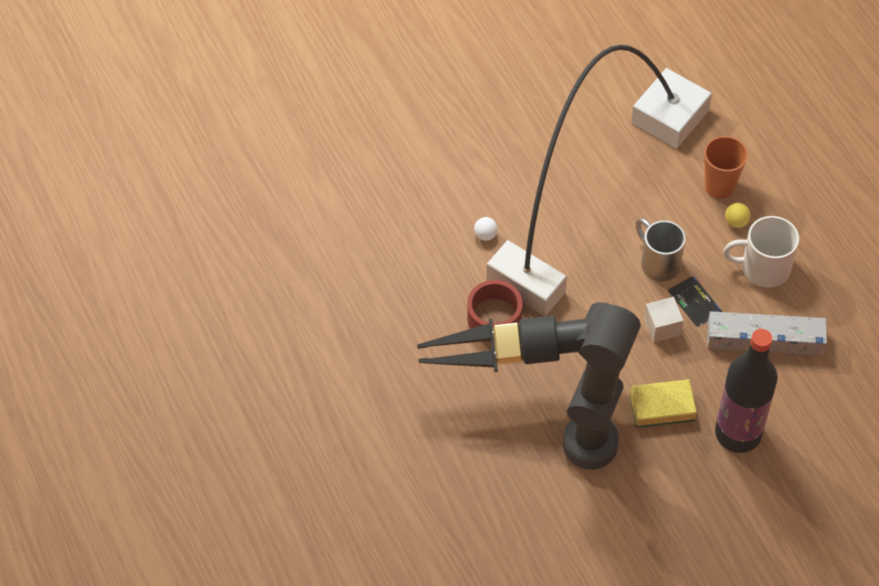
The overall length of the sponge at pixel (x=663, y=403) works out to 0.1 m.
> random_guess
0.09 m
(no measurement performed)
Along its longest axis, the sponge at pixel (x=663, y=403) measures 0.1 m.
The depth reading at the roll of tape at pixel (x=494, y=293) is 3.22 m.
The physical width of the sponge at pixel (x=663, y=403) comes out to 0.07 m.
